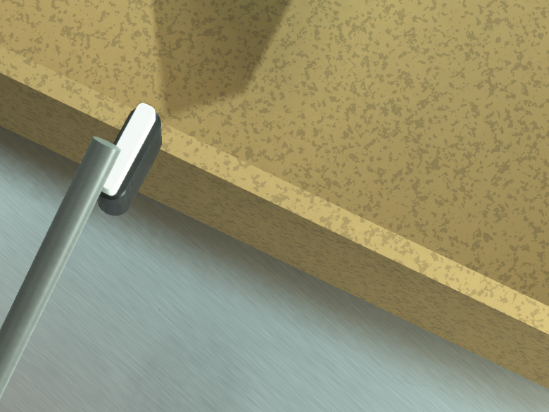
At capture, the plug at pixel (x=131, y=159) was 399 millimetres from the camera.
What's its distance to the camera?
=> 399 millimetres
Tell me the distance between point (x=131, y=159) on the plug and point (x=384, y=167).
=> 271 millimetres
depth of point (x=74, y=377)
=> 642 millimetres
